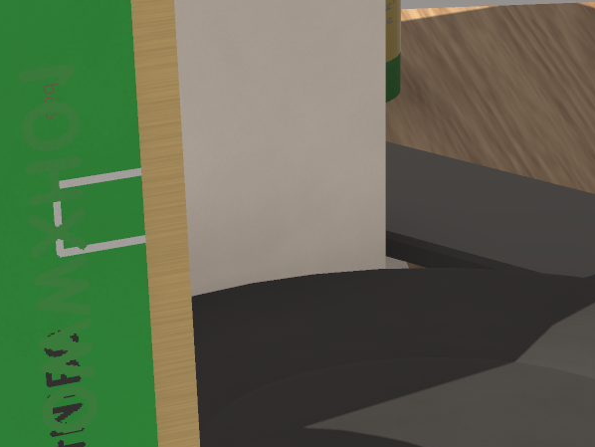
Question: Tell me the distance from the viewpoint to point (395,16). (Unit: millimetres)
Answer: 1190 mm or so.

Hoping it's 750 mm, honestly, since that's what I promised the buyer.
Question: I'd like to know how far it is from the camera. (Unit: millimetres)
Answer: 1190 mm.

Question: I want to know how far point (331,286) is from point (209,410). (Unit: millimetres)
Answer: roughly 83 mm

